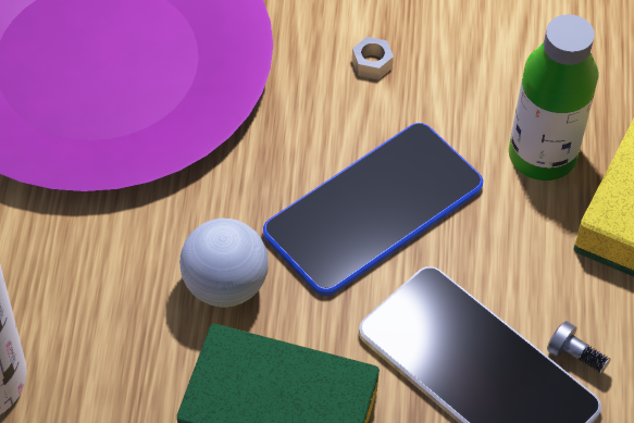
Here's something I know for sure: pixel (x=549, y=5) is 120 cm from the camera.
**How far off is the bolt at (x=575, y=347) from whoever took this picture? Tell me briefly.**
Seen from the camera, the bolt at (x=575, y=347) lies at a depth of 102.6 cm.

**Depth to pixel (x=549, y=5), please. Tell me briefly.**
Pixel (x=549, y=5) is at a depth of 120 cm.

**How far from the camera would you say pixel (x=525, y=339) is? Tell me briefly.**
The range from the camera to pixel (x=525, y=339) is 103.8 cm.

